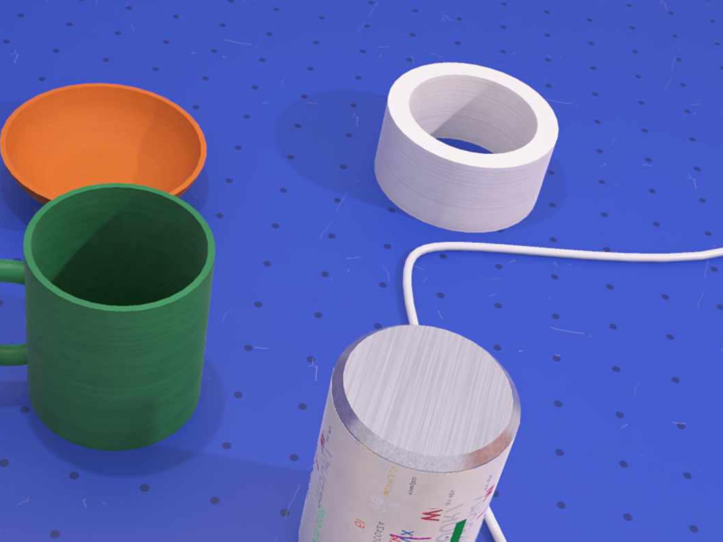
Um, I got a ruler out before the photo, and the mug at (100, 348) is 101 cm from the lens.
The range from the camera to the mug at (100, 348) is 101 cm.
